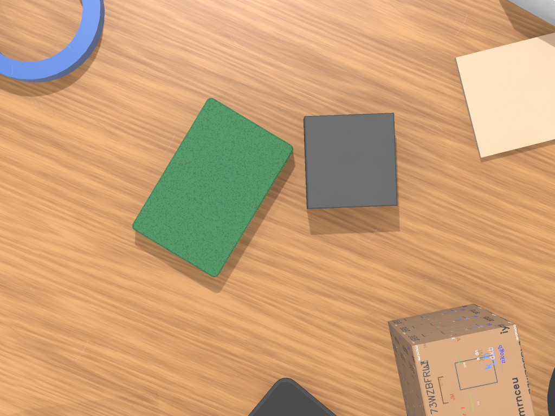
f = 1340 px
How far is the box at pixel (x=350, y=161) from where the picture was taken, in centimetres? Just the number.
93.4
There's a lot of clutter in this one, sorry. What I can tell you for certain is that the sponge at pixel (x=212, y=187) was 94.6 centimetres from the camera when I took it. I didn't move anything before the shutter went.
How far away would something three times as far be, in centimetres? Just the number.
283.8
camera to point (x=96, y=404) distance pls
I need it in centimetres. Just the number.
97.1
